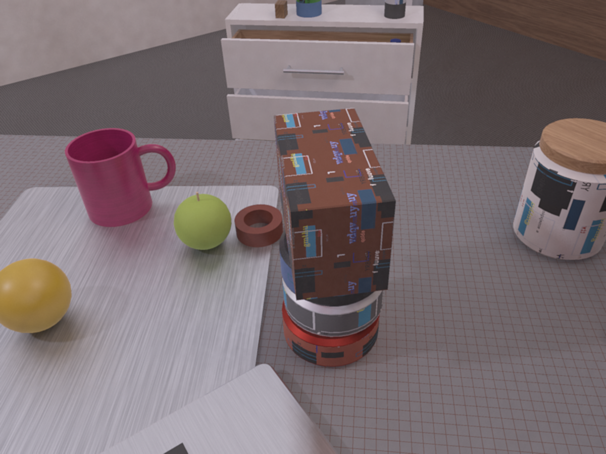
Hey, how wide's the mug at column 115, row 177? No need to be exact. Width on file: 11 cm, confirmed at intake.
11 cm

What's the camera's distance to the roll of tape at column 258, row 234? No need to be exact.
It's 57 cm away.

